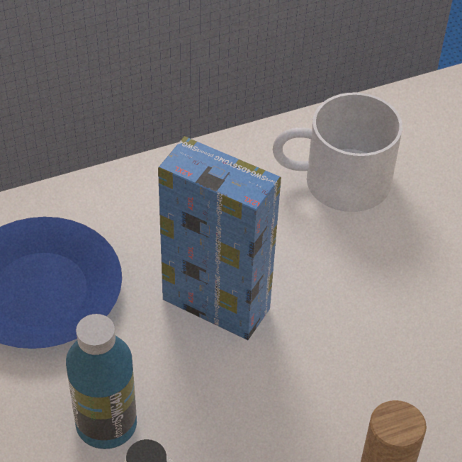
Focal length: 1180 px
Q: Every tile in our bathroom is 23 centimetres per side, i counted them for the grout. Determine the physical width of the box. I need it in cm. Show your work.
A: Distance from the camera ≈ 102.0 cm
Opposite edges: (160, 233), (274, 243)
Size in pixels = √((274 - 160)² + (243 - 233)²) = 114 px
Physical size = distance from the camera · size in pixels / focal length = 102.0 · 114 / 1180 = 9.9 cm
